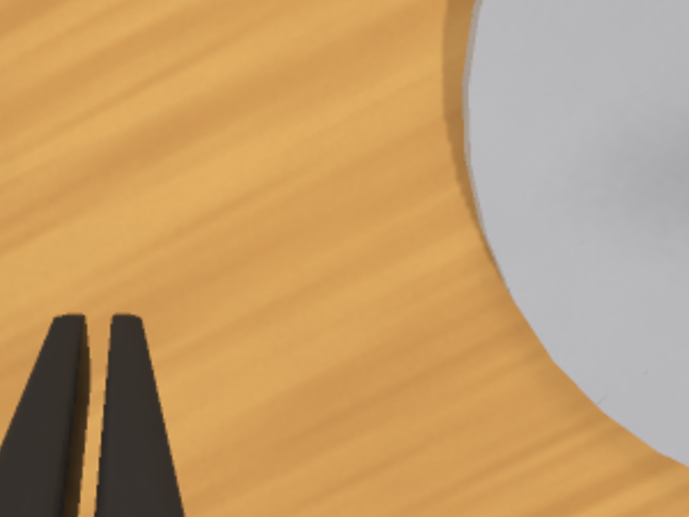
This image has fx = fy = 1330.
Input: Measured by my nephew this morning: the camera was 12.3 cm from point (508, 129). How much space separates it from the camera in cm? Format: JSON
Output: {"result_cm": 12.3}
